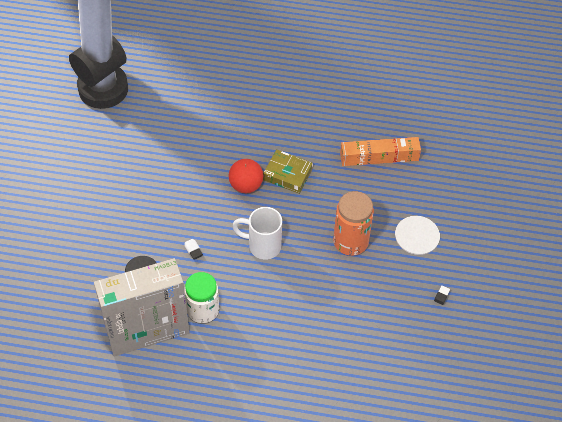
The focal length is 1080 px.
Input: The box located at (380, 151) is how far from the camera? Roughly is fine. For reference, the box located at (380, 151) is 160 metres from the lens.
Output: 160 metres can't be right. It looks like about 2.4 metres.
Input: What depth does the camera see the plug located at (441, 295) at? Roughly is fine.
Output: 2.2 metres
